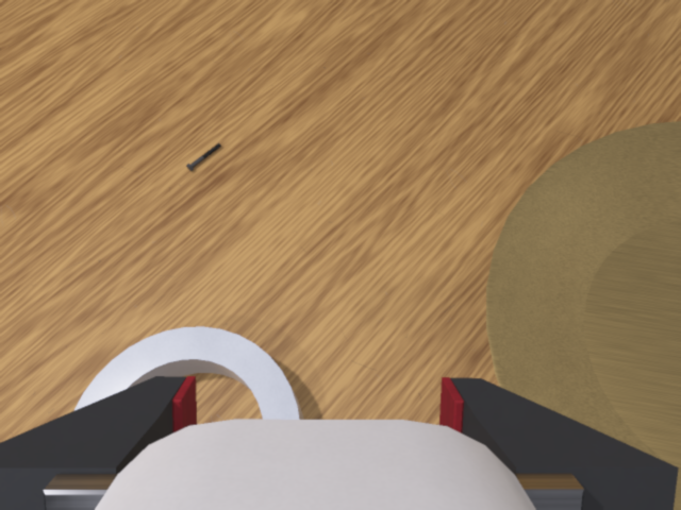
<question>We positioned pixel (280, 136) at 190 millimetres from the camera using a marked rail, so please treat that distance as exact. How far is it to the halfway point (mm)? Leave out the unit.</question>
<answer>95</answer>
